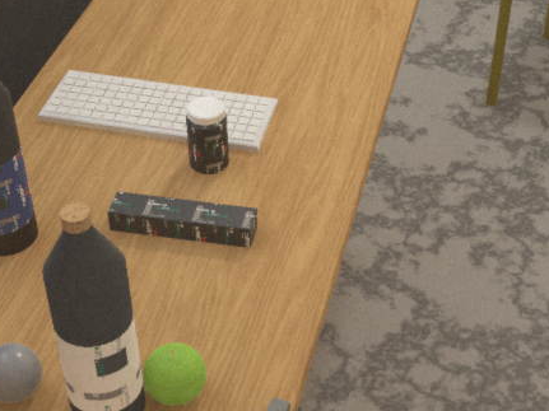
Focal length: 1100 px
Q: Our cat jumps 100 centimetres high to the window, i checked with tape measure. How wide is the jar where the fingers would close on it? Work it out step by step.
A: Depth ~ 160.5 cm
Endpoints: (188, 136), (227, 134)
Size in the image = sqrt((227 - 188)**2 + (136 - 134)**2) = 39 px
Real size = depth * size in the image / focal length = 160.5 * 39 / 1100 = 5.7 cm
